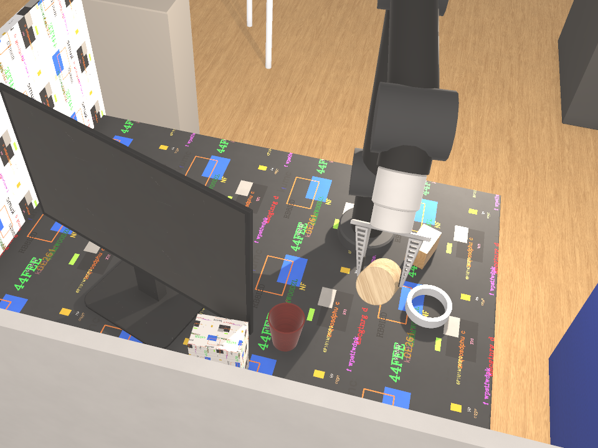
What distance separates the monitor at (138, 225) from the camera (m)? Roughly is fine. 1.16m
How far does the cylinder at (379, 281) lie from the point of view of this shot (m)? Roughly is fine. 0.94m
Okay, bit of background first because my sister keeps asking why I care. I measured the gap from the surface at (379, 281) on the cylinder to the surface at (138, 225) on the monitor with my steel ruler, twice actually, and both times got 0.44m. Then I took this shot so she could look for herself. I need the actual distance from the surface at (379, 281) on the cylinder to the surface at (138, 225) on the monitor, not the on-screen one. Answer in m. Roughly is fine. 0.44m
